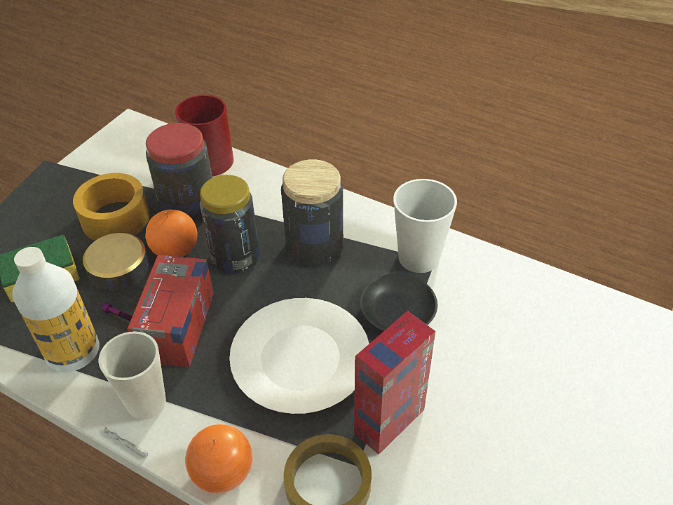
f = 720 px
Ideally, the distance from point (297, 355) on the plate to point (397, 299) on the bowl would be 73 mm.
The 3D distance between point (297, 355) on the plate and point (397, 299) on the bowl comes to 159 mm.
